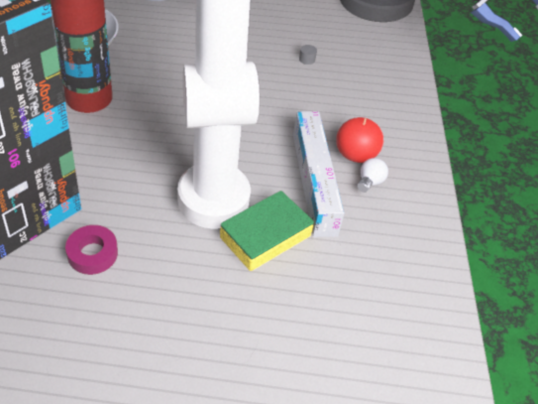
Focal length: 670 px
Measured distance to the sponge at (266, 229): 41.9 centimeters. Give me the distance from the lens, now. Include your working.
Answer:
Distance: about 41.9 cm (given)
No estimate is needed, so the answer is 41.9 cm.
